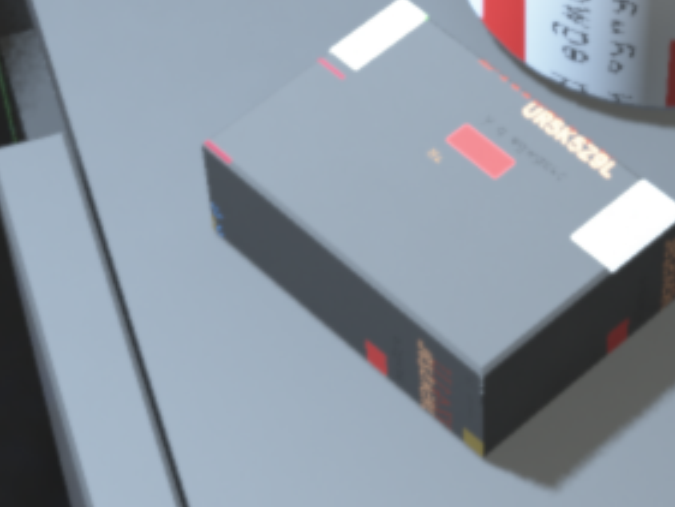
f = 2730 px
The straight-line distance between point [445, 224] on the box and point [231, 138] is 1.5 inches.
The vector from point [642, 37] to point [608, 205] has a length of 1.4 inches.
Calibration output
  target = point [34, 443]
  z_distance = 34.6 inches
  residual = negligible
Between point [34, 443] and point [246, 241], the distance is 16.3 inches.
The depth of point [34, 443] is 34.6 inches.
